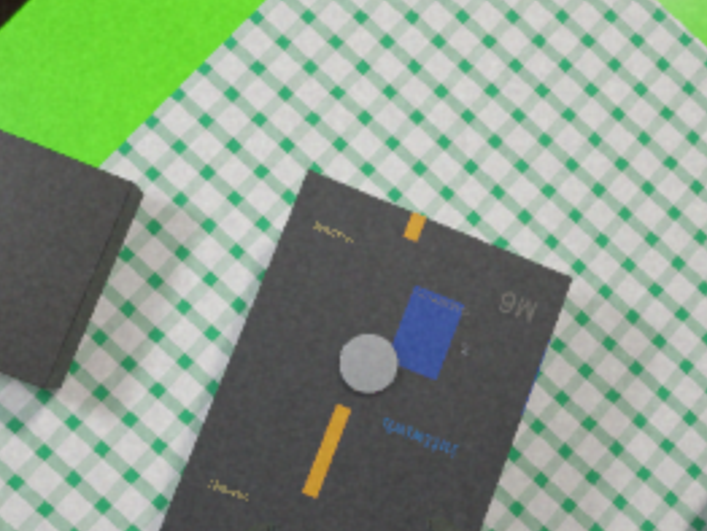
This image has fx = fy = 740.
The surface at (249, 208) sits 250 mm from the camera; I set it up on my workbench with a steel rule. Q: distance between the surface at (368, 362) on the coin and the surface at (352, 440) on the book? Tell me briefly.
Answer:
24 mm
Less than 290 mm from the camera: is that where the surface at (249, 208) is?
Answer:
yes
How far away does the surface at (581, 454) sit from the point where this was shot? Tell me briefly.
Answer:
The depth is 246 mm.
